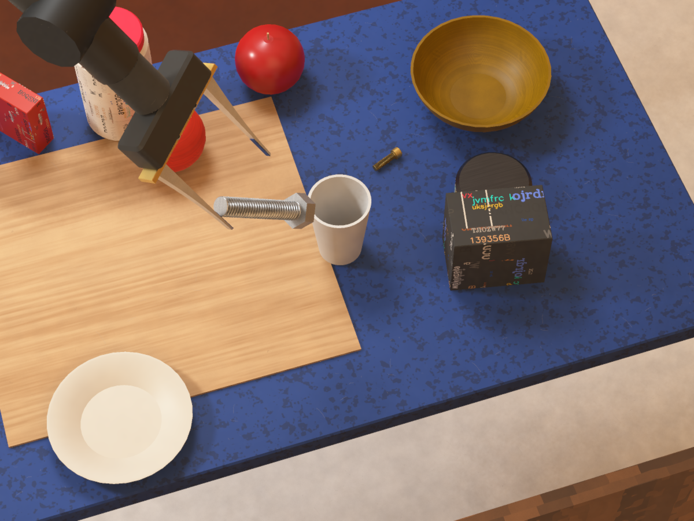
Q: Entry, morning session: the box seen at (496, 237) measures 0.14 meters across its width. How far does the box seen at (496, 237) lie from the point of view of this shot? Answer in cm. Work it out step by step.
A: Actual span ≈ 14.0 cm (as stated)
Endpoints: (443, 242), (551, 232)
Apparent span = √((551 - 443)² + (242 - 232)²) = 108 px
Focal length ≈ 1640 px
Depth = focal length × actual span / apparent span = 1640 × 14.0 / 108 = 212.6 cm
